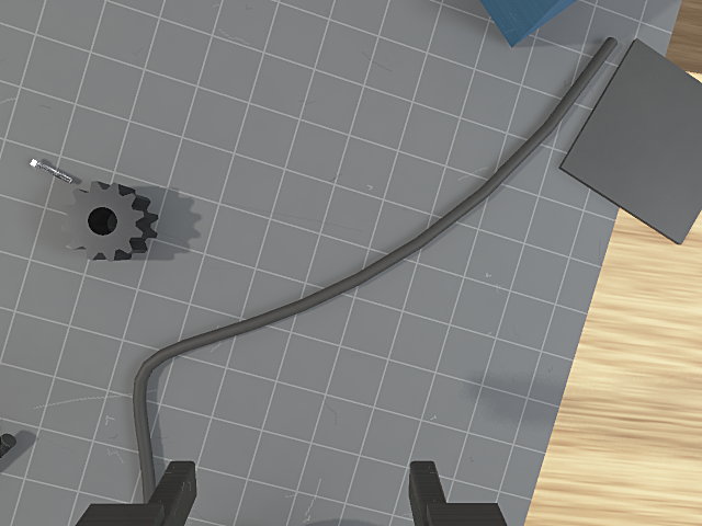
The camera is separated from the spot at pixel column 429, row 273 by 0.255 m.
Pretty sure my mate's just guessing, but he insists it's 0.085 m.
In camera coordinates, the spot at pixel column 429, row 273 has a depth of 0.255 m.
